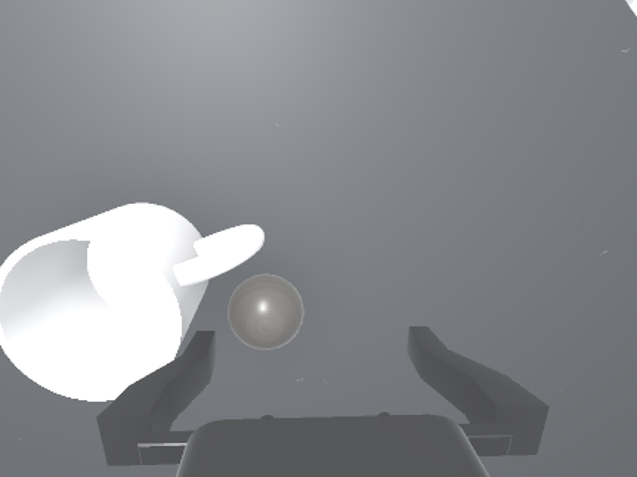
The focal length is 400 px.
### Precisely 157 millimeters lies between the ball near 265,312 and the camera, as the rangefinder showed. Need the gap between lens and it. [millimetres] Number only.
157

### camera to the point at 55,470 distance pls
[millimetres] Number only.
195

